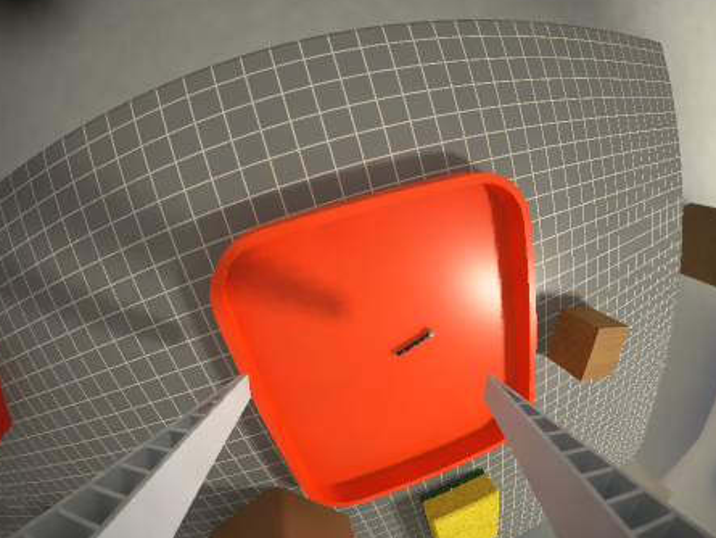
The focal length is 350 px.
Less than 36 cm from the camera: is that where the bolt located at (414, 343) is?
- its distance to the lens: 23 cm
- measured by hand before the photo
yep
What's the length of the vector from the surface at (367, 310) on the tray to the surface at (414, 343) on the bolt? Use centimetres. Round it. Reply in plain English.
I get 4 cm.
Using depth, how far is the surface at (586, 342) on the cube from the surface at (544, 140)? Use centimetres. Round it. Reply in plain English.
16 cm
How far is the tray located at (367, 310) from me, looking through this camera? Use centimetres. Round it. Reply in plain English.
That's 22 cm.
